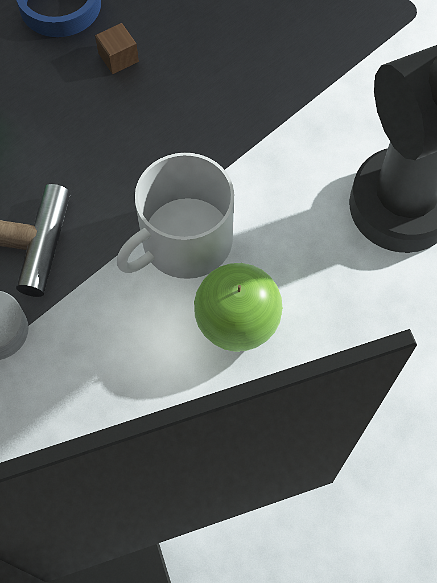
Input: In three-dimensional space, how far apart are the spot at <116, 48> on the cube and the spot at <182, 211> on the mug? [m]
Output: approx. 0.194m
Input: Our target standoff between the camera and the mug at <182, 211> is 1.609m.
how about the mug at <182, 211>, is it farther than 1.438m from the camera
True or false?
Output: false
